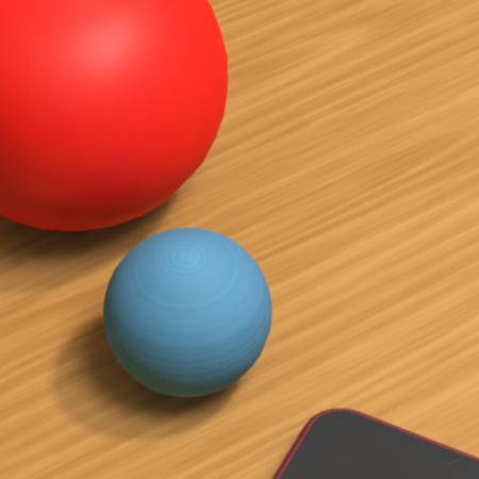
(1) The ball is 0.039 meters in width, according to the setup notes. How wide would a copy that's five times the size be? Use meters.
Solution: 0.195 meters.
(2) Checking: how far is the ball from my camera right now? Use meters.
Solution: 0.538 meters.
